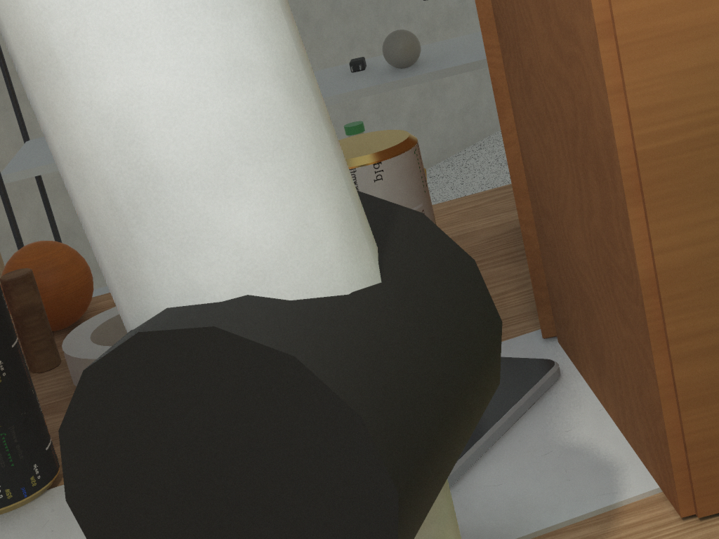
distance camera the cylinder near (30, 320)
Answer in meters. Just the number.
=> 0.897
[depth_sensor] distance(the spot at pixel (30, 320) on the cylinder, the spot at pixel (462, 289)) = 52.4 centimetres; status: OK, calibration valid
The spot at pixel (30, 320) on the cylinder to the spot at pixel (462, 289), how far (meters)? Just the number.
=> 0.524
